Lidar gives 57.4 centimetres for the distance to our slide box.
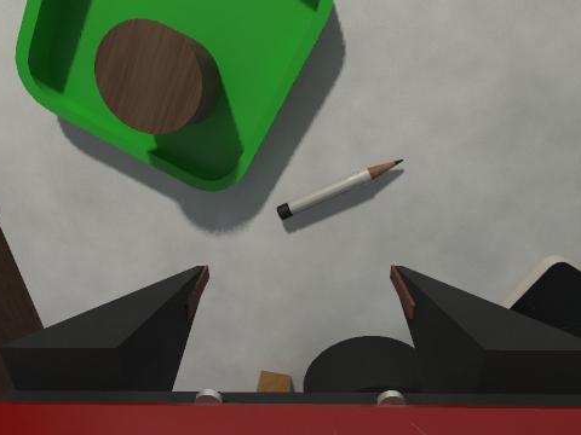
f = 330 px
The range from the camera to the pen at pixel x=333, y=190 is 21.1 centimetres.
